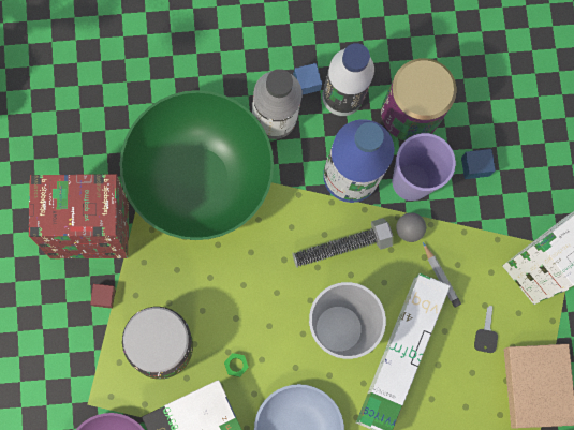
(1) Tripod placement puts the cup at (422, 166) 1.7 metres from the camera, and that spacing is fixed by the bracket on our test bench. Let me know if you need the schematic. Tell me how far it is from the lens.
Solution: 1.7 metres
